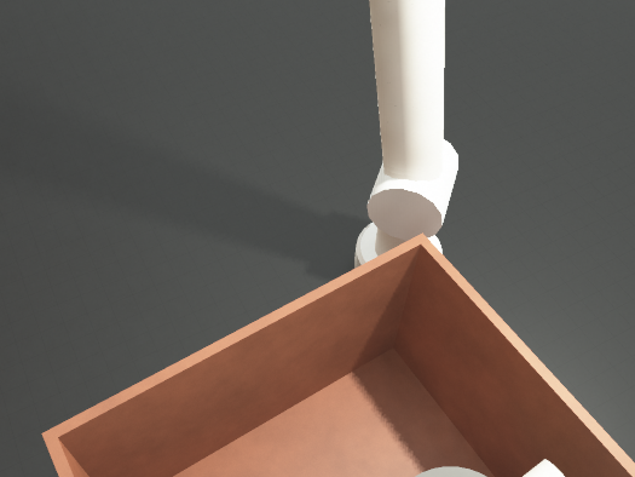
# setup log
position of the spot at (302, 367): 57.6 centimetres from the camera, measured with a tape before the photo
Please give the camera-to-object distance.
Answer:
57.6 centimetres
